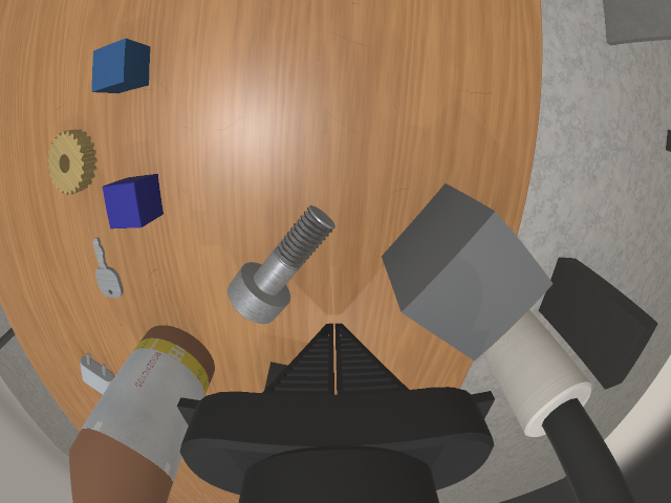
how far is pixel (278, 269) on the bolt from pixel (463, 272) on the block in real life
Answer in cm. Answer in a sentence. Measured point to point, pixel (463, 272) on the block and pixel (278, 269) on the bolt are 8.1cm apart.
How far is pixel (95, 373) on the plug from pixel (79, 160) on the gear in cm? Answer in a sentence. In the real scene, pixel (95, 373) on the plug and pixel (79, 160) on the gear are separated by 19.4cm, point to point.
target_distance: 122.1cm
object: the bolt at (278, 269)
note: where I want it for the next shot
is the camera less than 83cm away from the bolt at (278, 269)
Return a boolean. true
